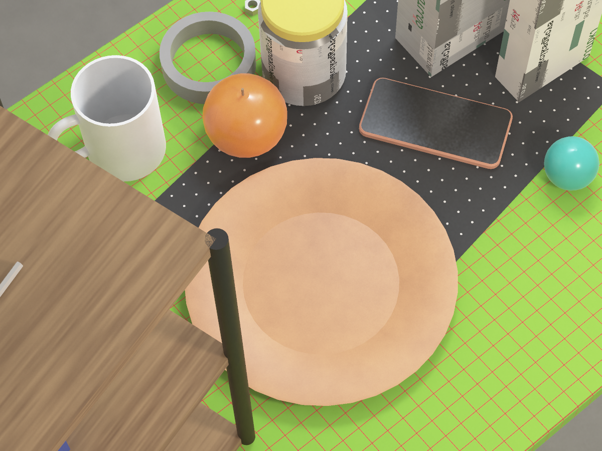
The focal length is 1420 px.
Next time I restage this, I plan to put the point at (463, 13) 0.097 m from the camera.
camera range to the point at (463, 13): 1.391 m
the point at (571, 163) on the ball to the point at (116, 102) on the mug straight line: 0.452 m
